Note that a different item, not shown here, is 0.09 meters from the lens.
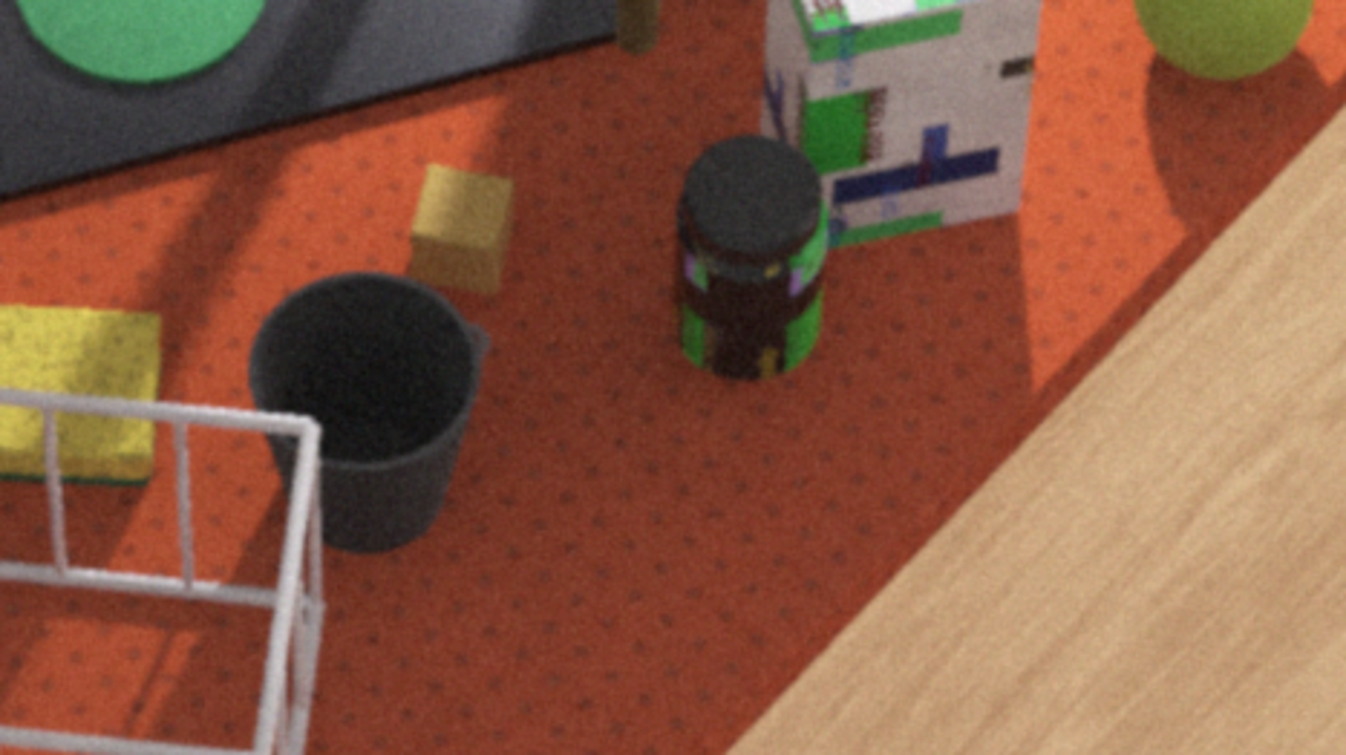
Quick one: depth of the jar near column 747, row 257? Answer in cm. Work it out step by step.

Actual span ≈ 5.8 cm
Opposite edges: (676, 253), (823, 260)
Span in pixels = √((823 − 676)² + (260 − 253)²) = 147 px
Focal length ≈ 7890 px
Depth = focal length × actual span / span in pixels = 7890 × 5.8 / 147 = 311.3 cm
